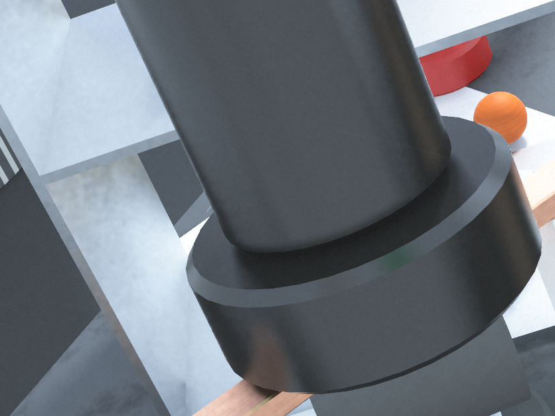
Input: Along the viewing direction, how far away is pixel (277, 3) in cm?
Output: 26.1
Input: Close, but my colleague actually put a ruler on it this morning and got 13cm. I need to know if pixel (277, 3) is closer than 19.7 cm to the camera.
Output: yes
